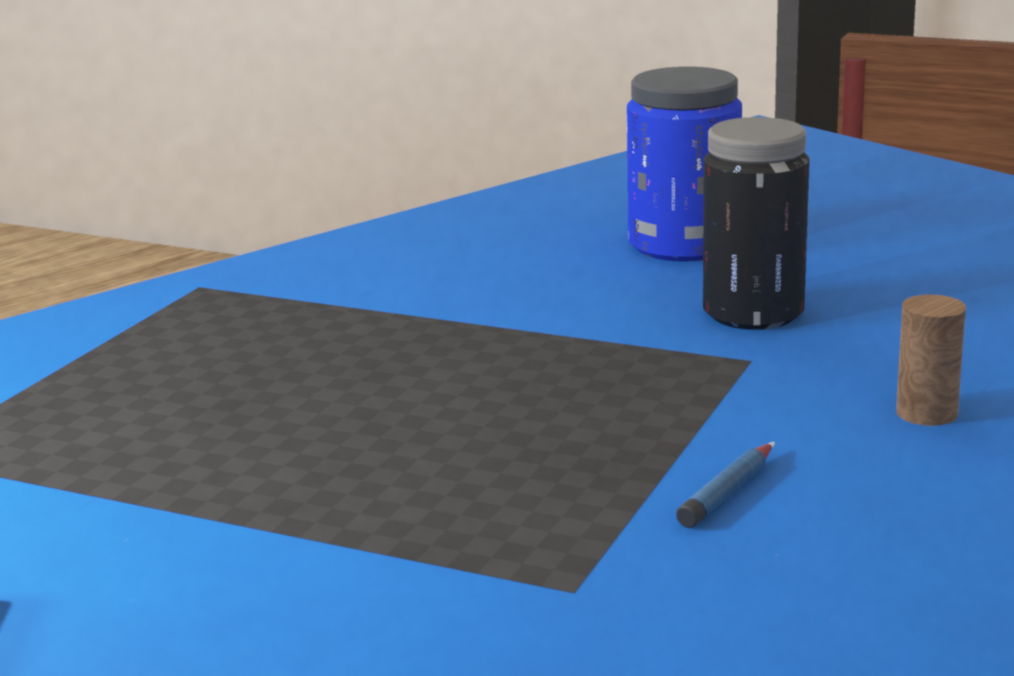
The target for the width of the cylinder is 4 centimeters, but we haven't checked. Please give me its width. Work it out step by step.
Distance ≈ 91.6 cm
Endpoints: (899, 358), (960, 361)
Size in the image = √((960 - 899)² + (361 - 358)²) = 61 px
Focal length ≈ 1620 px
Physical size = distance · size in the image / focal length = 91.6 · 61 / 1620 = 3.4 cm
